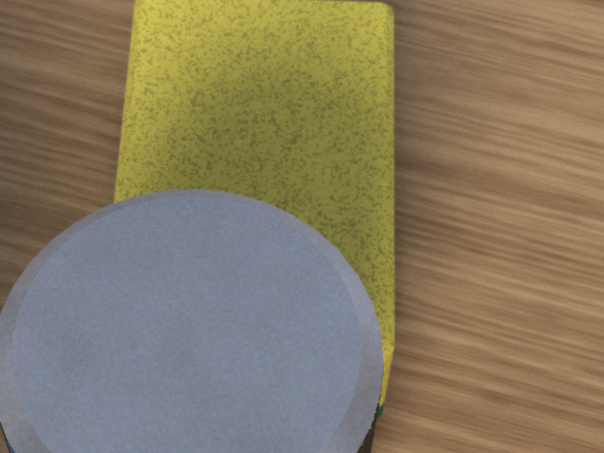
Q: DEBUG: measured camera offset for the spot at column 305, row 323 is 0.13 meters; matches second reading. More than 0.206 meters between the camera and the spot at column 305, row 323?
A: no
